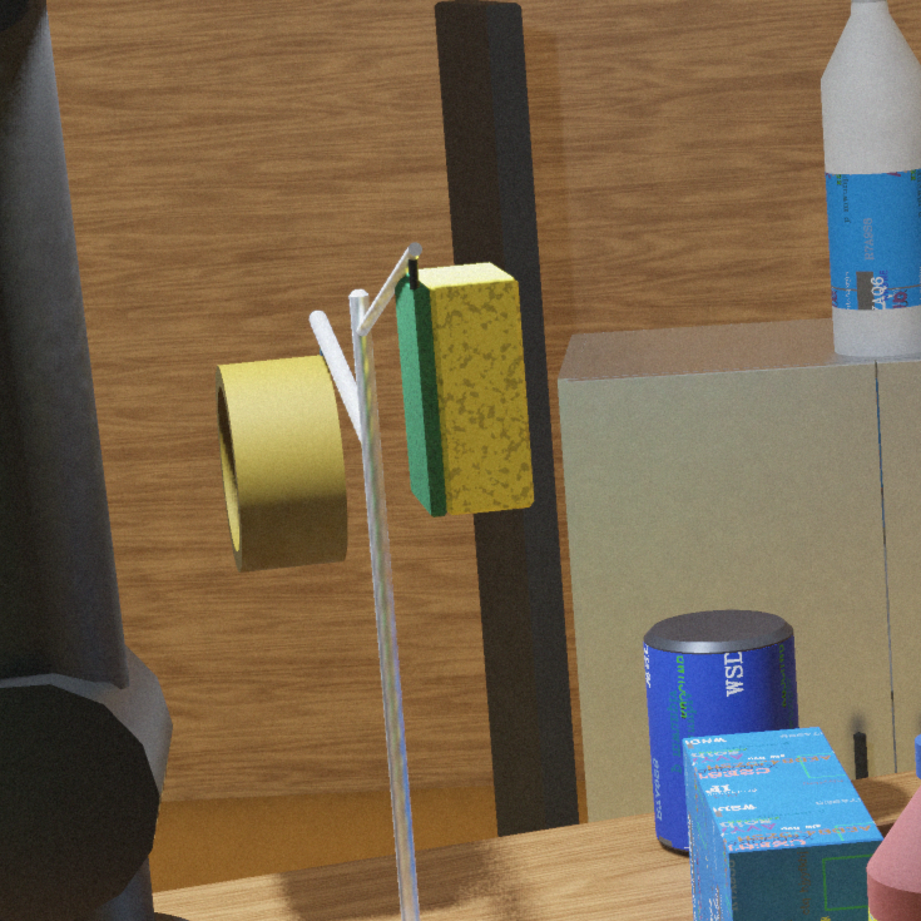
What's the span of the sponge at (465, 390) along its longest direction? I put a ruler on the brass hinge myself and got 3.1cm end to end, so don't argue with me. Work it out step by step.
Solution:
Depth ≈ 118.8 cm
Edges: (454, 265), (474, 511)
Size in pixels = √((474 - 454)² + (511 - 265)²) = 247 px
Focal length ≈ 3230 px
True size = depth × size in pixels / focal length = 118.8 × 247 / 3230 = 9.1 cm
